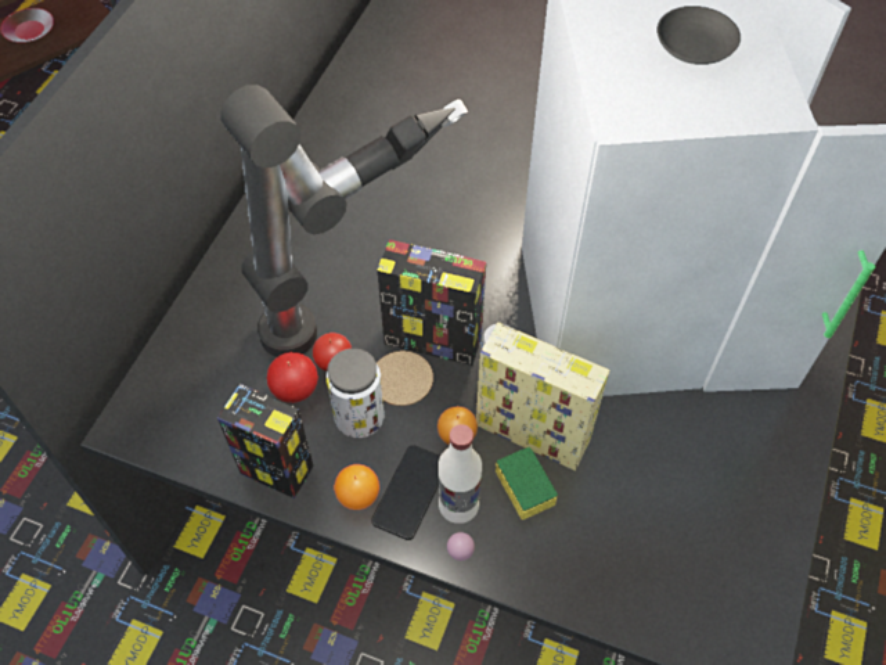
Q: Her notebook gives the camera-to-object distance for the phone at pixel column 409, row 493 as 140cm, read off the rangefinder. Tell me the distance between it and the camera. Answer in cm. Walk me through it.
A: Depth: about 140.0 cm, as given
There's nothing to calculate: the depth is 140.0 cm.
